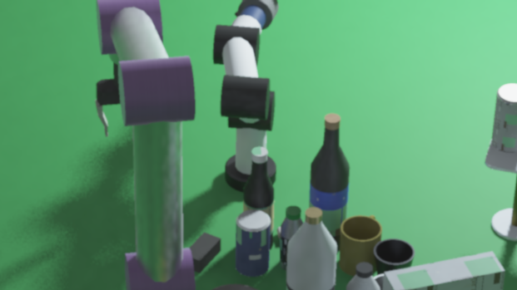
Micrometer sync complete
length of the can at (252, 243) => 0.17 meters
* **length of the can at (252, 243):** 0.17 meters
